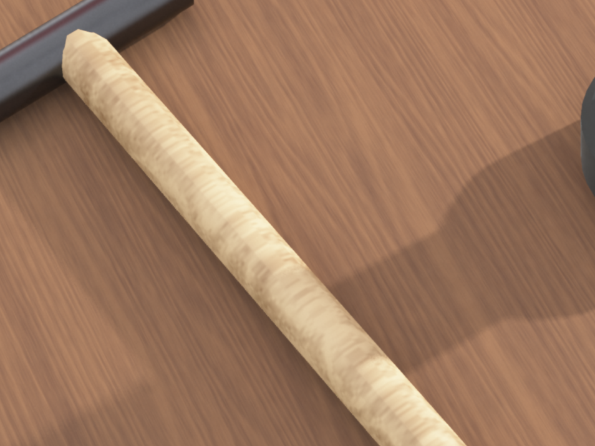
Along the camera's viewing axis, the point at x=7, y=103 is 1005 mm out.
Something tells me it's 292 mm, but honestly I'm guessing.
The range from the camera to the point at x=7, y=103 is 1005 mm.
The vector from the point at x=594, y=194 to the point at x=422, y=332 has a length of 92 mm.
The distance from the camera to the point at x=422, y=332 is 941 mm.
